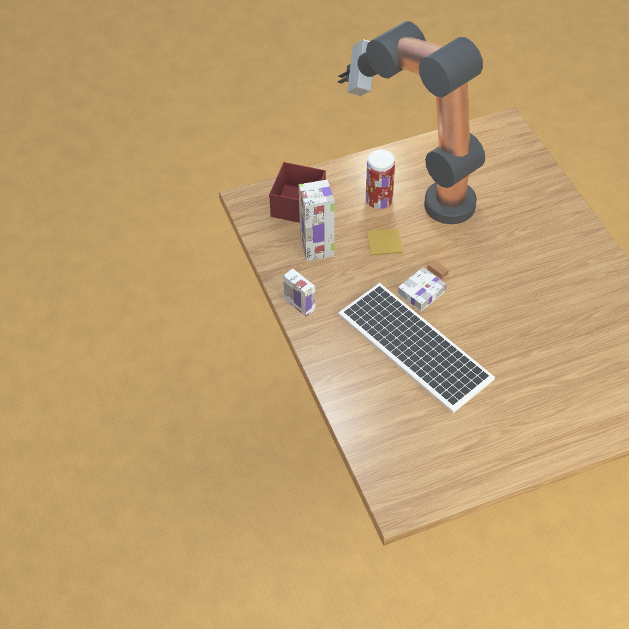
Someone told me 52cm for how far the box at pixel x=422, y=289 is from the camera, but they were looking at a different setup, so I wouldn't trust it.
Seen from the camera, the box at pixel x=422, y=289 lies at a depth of 260cm.
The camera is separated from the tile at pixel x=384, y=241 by 272cm.
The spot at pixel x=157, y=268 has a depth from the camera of 348cm.
